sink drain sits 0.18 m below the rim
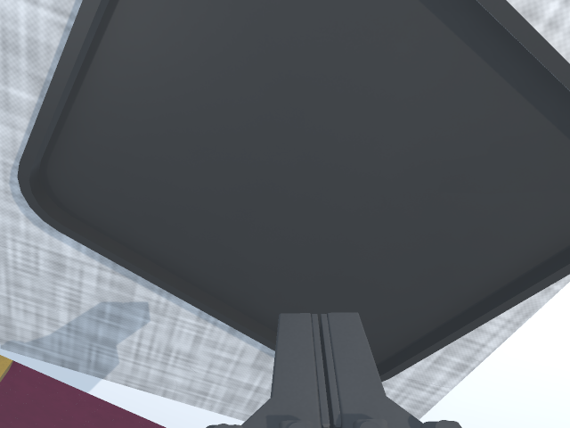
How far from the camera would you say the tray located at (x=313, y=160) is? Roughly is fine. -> 0.18 m.
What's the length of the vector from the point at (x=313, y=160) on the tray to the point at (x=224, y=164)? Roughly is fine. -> 0.04 m.
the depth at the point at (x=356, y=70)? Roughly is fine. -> 0.16 m.
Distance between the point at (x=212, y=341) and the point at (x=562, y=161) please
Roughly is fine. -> 0.2 m.
